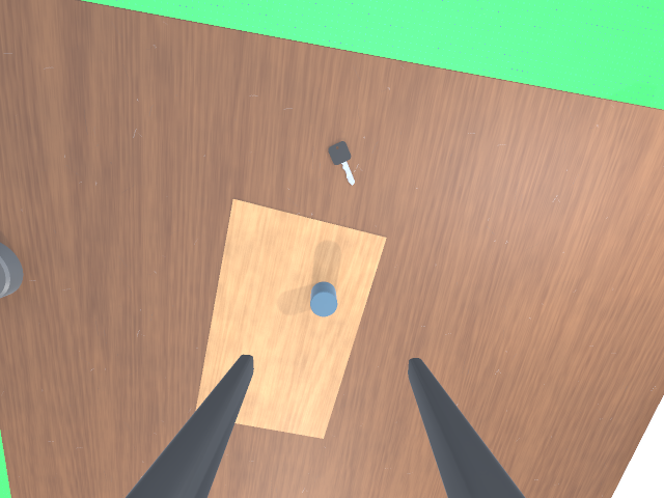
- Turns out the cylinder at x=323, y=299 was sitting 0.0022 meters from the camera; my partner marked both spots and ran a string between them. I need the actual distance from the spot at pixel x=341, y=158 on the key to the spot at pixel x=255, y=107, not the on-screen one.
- 0.13 meters
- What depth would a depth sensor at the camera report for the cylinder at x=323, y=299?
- I think there's been a mix-up: it looks like 0.41 meters, not 0.0022 meters.
